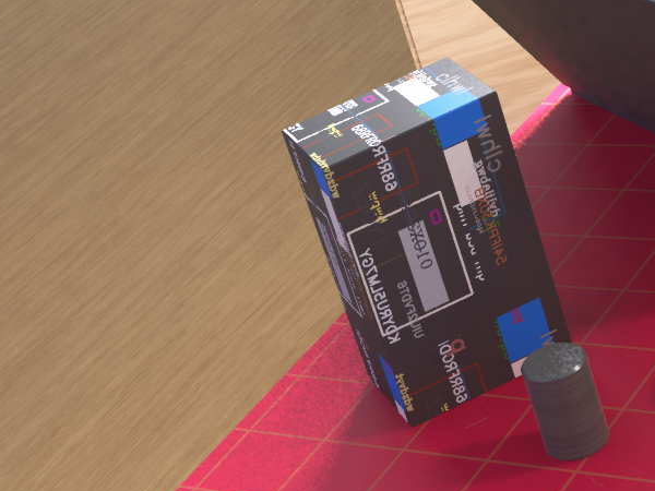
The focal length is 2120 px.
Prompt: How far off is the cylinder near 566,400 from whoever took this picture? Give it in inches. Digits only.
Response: 42

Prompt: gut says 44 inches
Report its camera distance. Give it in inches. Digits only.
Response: 42

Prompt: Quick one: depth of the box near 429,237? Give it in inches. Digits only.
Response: 44

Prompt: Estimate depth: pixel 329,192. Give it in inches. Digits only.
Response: 43

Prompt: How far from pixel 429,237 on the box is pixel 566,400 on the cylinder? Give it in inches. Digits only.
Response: 4.7

